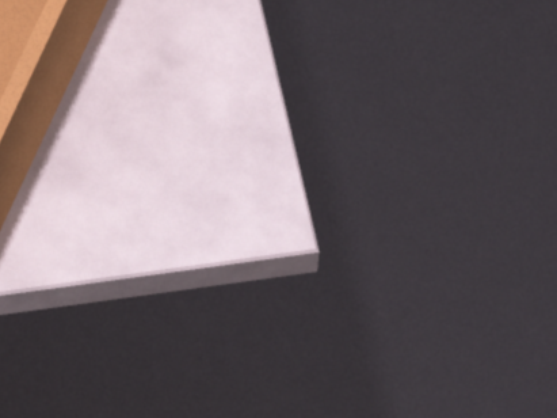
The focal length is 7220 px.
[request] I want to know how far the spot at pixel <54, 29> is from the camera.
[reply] 4.93 m.
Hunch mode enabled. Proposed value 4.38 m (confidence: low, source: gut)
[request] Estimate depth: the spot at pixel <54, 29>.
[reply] 4.93 m.
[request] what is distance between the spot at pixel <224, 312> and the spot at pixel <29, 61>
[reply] 0.78 m.
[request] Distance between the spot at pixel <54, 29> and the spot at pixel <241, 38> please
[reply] 0.19 m.
